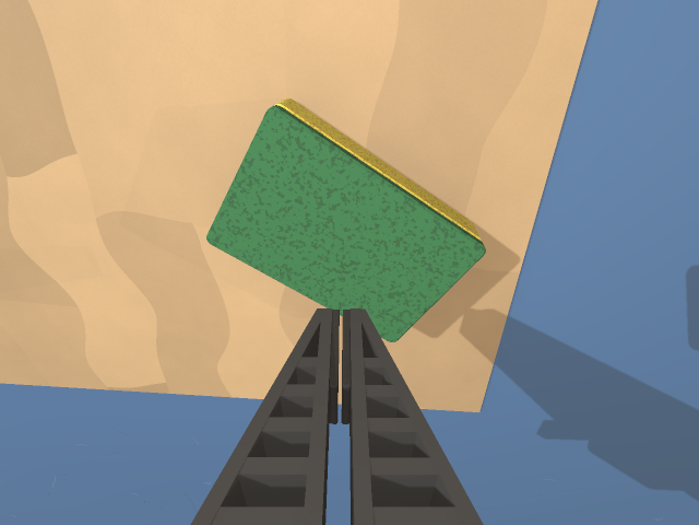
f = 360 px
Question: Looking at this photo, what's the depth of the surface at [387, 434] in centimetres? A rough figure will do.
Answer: 8 cm

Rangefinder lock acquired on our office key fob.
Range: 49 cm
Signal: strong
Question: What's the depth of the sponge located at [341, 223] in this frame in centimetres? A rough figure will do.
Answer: 14 cm

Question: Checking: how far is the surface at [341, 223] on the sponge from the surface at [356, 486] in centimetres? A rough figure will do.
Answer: 9 cm

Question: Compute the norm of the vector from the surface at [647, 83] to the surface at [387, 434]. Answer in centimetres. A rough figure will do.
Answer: 15 cm

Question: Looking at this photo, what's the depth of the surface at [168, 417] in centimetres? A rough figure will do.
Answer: 26 cm

